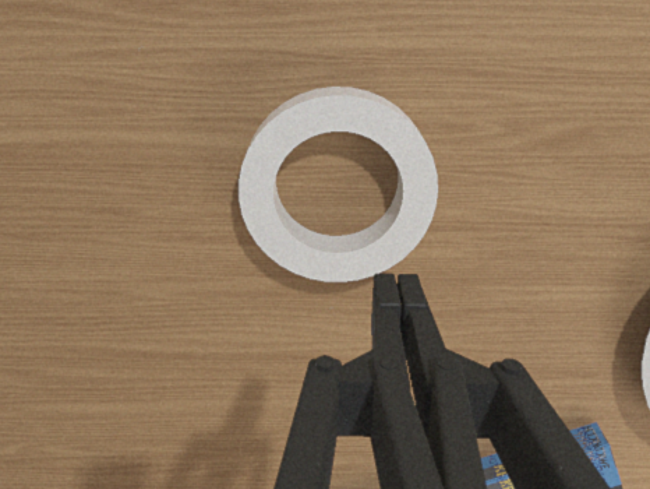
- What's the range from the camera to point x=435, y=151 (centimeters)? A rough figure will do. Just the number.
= 37
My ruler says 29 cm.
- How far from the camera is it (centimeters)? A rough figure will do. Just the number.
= 29
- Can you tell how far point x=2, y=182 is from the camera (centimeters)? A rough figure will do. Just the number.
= 29
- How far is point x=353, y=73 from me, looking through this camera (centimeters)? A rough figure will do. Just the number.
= 27
